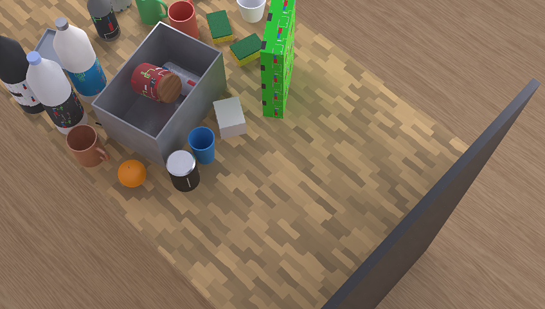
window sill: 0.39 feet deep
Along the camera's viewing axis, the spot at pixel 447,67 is 9.2 feet out.
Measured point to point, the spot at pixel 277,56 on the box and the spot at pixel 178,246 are 1.8 feet apart.
